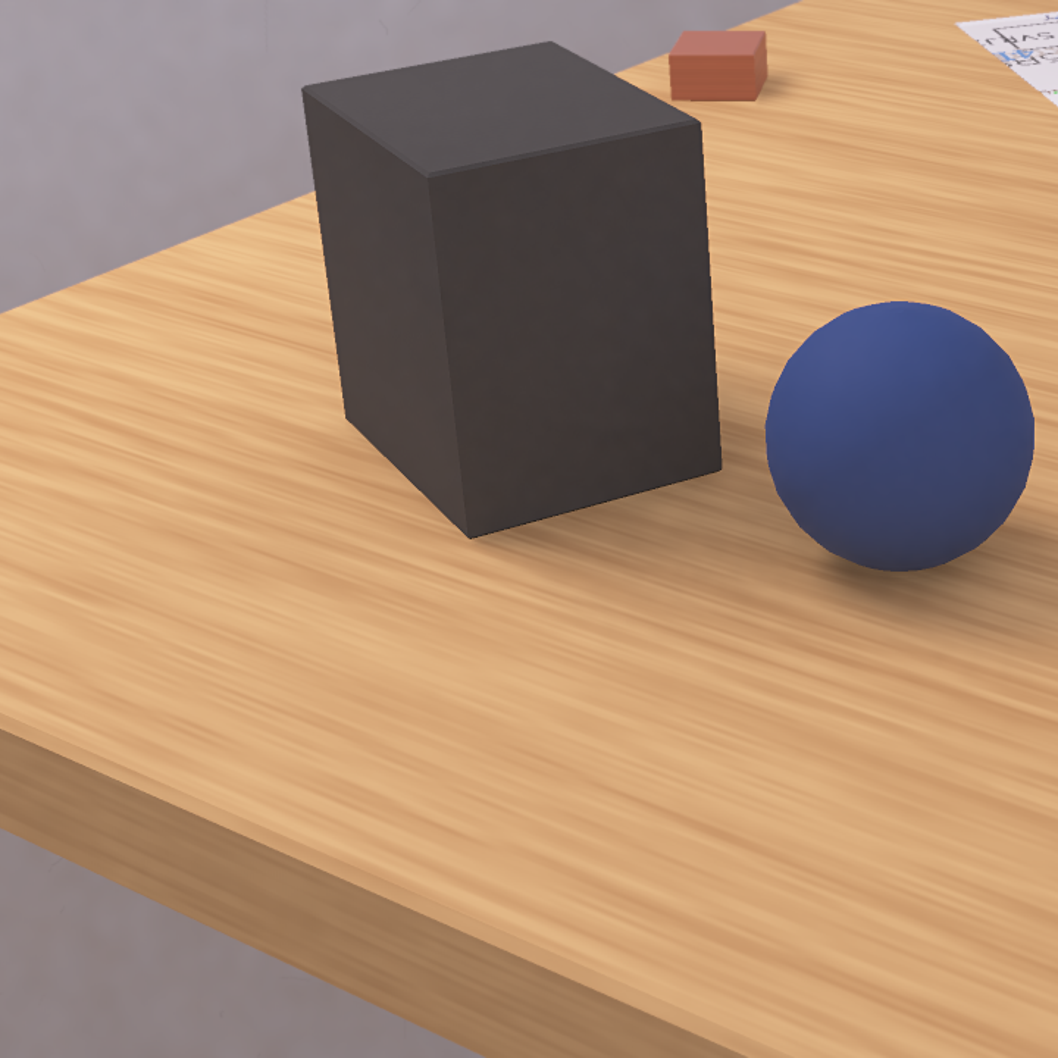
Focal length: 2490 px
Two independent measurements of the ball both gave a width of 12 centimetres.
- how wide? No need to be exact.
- 12 centimetres
